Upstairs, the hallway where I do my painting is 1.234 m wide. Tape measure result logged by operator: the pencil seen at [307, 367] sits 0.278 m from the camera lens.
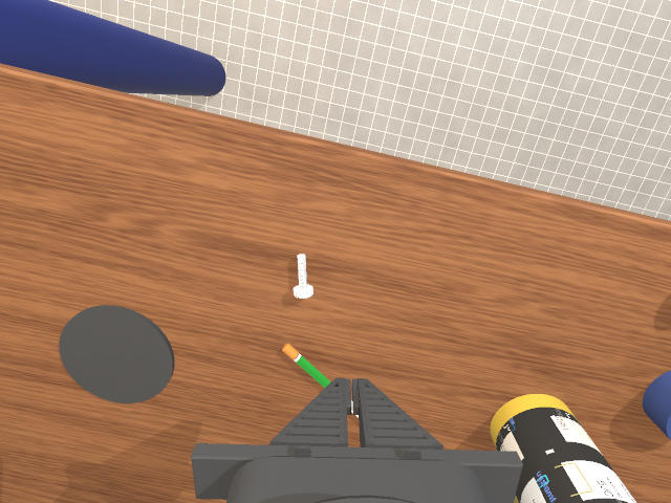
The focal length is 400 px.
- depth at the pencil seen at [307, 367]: 0.278 m.
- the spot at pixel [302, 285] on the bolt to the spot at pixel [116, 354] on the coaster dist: 0.144 m.
